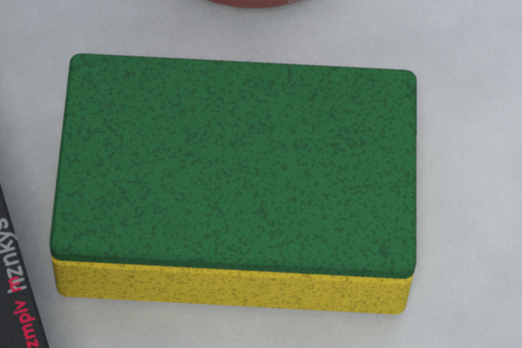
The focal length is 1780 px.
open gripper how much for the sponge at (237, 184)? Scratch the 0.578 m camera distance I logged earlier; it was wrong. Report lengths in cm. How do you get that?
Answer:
Depth ≈ 47.9 cm
Endpoints: (230, 305), (242, 62)
Size in the image = √((242 - 230)² + (305 - 62)²) = 243 px
Physical size = depth · size in the image / focal length = 47.9 · 243 / 1780 = 6.5 cm
